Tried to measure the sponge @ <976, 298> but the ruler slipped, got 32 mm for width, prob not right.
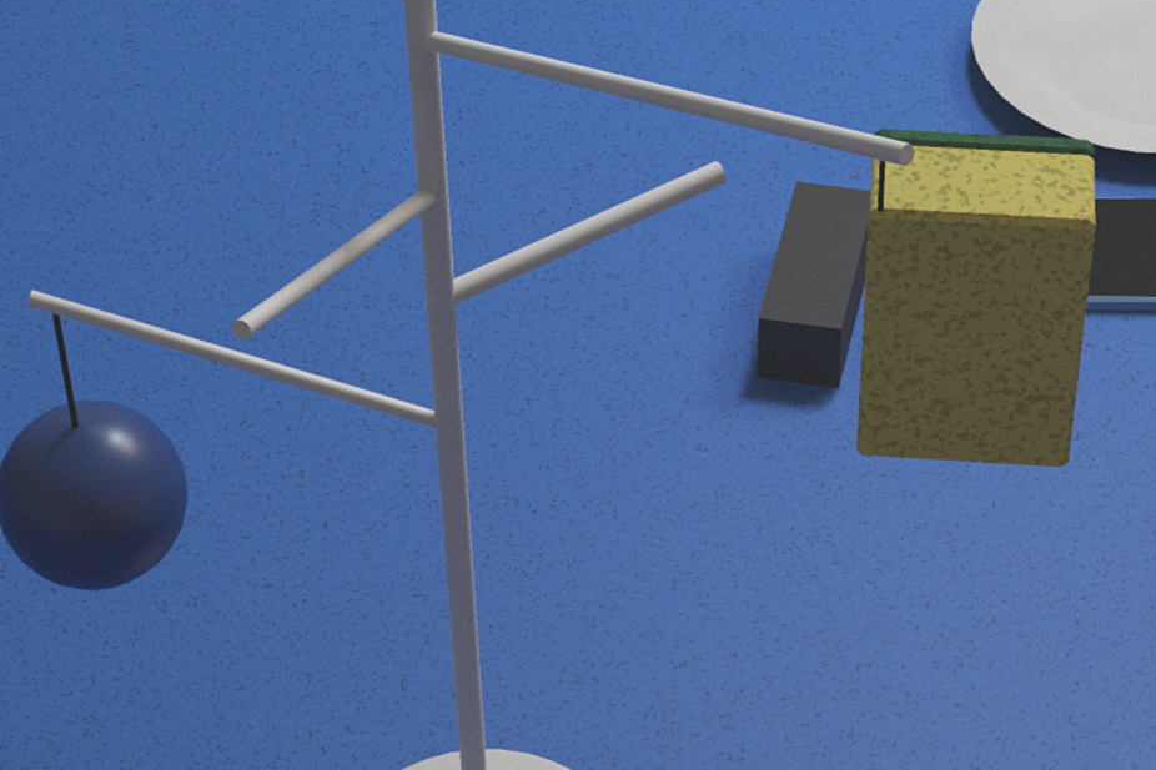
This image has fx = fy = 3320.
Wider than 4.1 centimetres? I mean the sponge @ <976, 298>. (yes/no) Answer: Yes.
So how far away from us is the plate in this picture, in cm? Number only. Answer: 167.5
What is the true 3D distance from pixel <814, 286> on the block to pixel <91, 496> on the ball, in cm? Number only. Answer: 45.2
